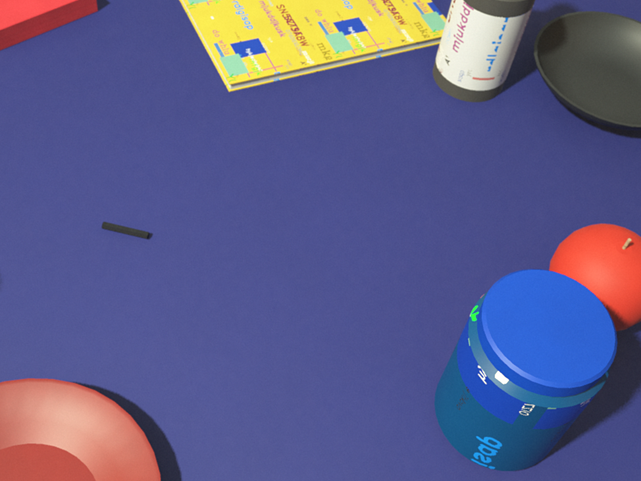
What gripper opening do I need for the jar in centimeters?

8.5 cm

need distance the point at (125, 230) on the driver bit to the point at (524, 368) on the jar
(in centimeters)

32.5 cm

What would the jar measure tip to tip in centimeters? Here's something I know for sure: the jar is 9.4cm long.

9.4 cm

